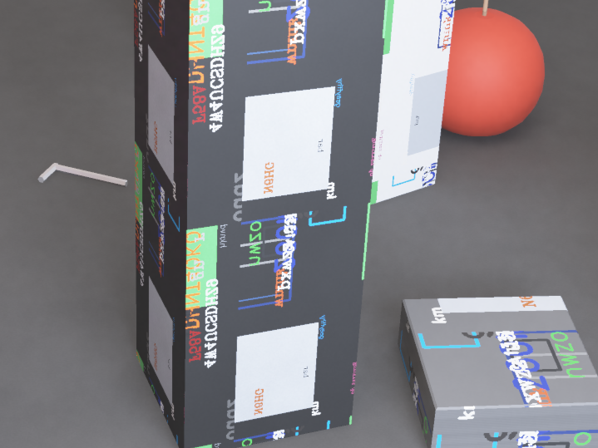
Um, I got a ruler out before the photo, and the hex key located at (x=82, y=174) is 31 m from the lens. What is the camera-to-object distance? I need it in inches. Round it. I think there's been a mix-up: it looks like 31 in, not 31 m.
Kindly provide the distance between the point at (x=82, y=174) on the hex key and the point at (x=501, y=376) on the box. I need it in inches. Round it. approximately 11 in
